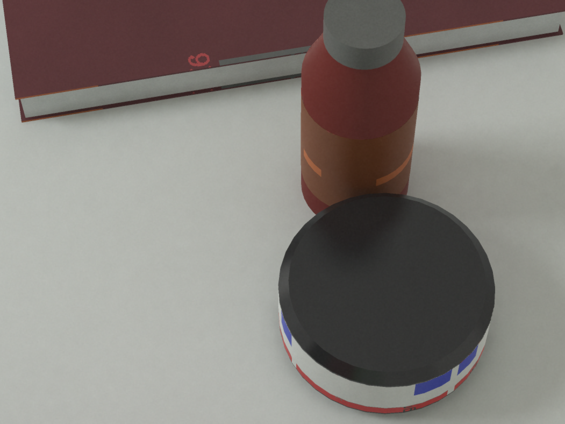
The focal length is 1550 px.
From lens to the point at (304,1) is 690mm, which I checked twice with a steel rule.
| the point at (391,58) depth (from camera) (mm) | 567 |
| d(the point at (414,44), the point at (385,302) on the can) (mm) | 145 |
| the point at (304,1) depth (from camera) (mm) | 690 |
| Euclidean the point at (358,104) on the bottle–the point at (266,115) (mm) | 110 |
